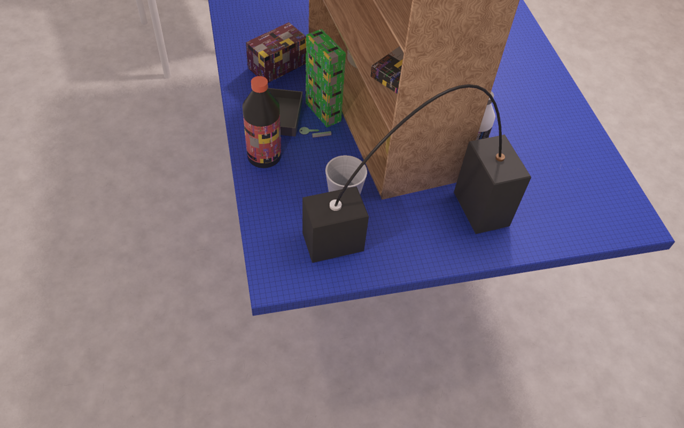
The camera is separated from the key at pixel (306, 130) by 136.1 cm.
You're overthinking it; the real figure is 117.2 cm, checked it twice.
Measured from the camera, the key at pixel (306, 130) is 117.2 cm away.
